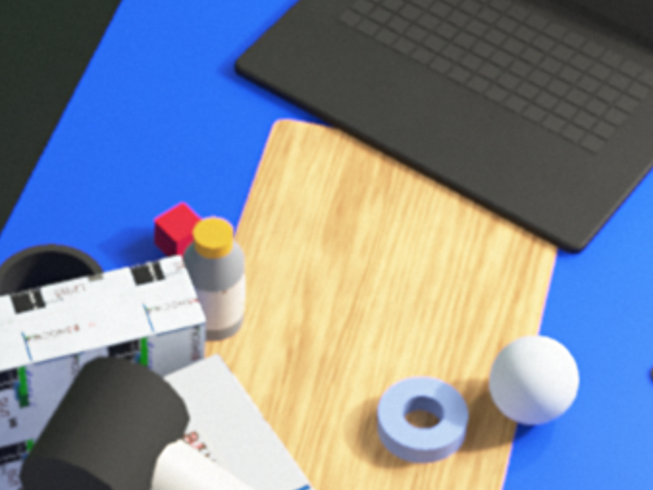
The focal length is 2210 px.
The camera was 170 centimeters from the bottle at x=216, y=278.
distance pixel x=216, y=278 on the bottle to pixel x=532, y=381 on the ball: 25 centimeters
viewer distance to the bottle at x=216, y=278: 170 centimeters
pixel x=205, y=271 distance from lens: 170 centimeters
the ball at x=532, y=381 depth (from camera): 167 centimeters
